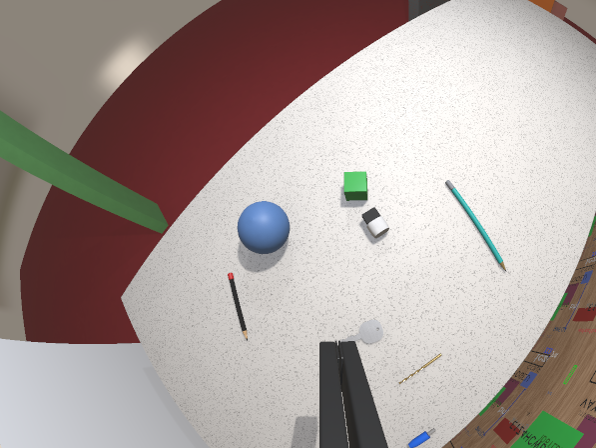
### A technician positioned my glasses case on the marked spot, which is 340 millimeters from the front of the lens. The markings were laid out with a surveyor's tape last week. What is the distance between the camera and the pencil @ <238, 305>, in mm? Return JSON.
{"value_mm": 321}

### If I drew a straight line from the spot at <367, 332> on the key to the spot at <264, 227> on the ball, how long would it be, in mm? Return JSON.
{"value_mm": 171}

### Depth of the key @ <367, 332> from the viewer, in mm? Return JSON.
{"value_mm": 265}

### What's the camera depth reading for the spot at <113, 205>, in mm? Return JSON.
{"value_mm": 1054}

